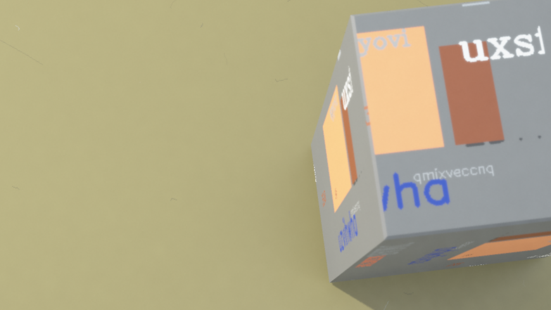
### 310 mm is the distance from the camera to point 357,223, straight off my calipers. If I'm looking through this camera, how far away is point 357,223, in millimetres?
310 mm

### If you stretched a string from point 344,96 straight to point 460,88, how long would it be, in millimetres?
49 mm

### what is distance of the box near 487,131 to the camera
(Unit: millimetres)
265 mm

